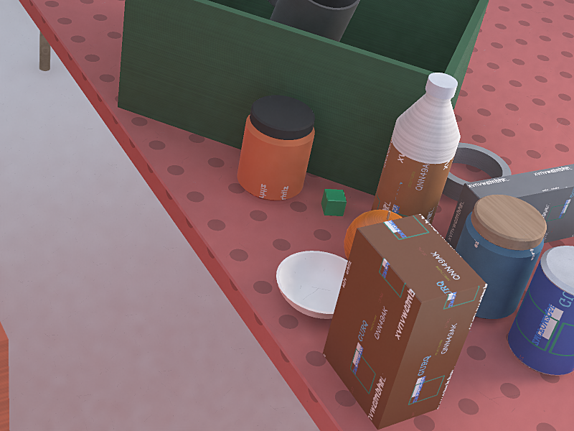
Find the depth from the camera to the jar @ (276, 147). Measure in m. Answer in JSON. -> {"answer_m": 1.035}
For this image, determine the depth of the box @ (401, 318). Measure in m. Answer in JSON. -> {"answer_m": 0.782}
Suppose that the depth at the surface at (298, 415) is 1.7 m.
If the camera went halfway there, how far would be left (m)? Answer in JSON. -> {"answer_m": 0.85}
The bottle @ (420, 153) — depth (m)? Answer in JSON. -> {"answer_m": 0.959}
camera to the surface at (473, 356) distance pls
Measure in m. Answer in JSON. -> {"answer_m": 0.922}
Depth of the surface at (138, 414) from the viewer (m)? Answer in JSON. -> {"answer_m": 1.642}
